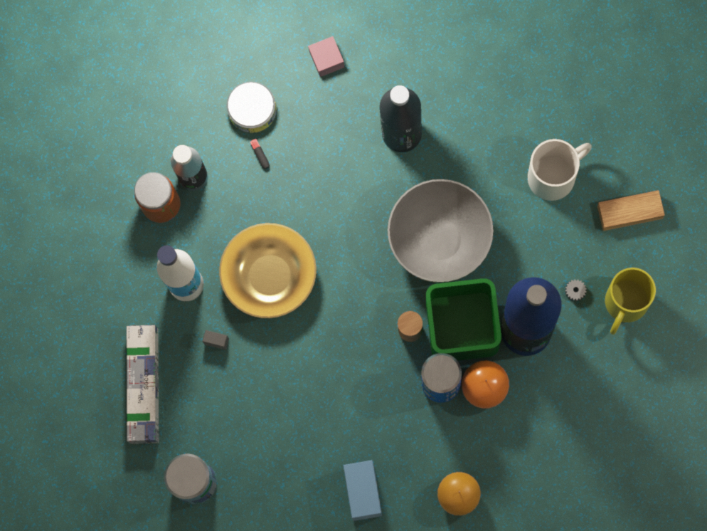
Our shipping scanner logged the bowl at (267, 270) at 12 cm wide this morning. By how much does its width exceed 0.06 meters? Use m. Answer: That comes to 0.06 meters.
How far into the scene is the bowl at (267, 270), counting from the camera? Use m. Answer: The camera is 2.23 meters from the bowl at (267, 270).
